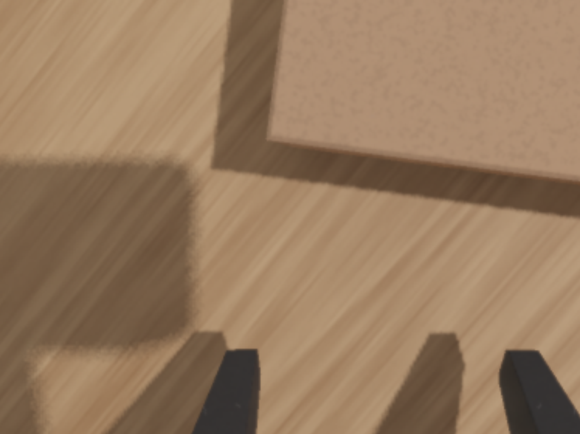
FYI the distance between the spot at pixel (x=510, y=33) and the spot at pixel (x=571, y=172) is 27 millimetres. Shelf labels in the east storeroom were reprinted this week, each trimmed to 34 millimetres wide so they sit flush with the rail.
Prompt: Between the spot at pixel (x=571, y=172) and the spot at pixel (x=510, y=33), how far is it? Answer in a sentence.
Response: The Euclidean distance from the spot at pixel (x=510, y=33) to the spot at pixel (x=571, y=172) measures 27 millimetres.

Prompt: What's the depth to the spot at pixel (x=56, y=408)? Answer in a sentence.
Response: The camera is separated from the spot at pixel (x=56, y=408) by 169 millimetres.

